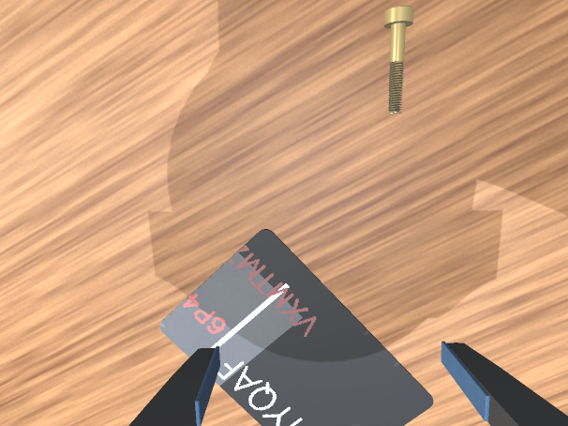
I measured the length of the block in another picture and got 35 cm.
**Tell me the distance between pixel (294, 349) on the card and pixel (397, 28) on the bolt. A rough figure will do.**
~10 cm

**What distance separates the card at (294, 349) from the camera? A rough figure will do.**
Approximately 13 cm.

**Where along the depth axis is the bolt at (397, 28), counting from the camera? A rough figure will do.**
It's 10 cm away.

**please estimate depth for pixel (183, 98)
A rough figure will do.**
That's 11 cm.

